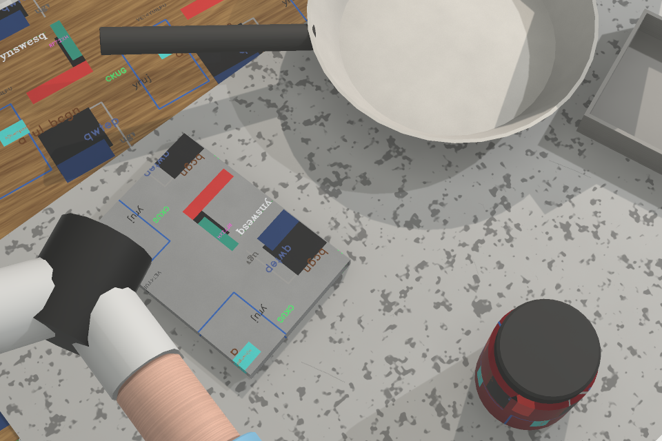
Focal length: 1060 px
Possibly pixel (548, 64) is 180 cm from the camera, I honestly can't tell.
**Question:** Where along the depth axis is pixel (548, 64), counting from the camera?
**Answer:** approx. 90 cm

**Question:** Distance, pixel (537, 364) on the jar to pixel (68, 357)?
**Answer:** approx. 35.1 cm

